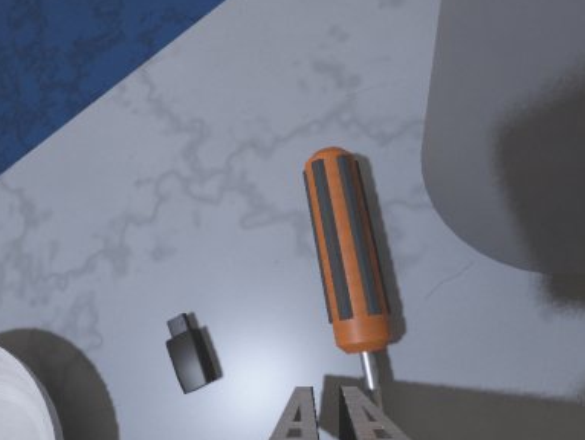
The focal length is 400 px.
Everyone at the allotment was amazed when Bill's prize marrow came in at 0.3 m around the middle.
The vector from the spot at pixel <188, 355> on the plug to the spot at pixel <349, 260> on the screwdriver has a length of 0.066 m.
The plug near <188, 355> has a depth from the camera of 0.14 m.
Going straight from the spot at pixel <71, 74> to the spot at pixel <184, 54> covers 1.509 m.
